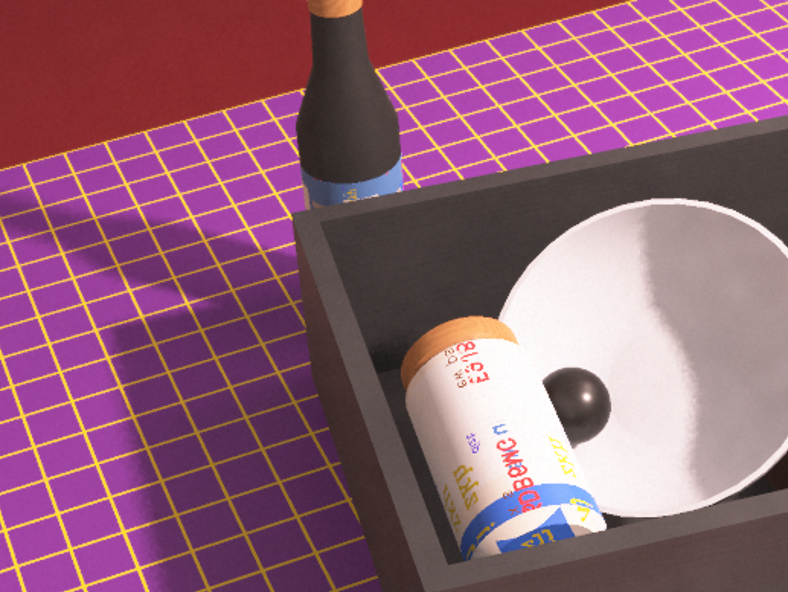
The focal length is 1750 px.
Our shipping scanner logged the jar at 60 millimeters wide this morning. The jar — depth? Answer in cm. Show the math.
True size = 6.0 cm (as stated)
Edge pixels: (427, 462), (555, 414)
Size in the image = √((555 - 427)² + (462 - 414)²) = 137 px
Distance from the camera = focal length × true size / size in the image = 1750 × 6.0 / 137 = 76.6 cm
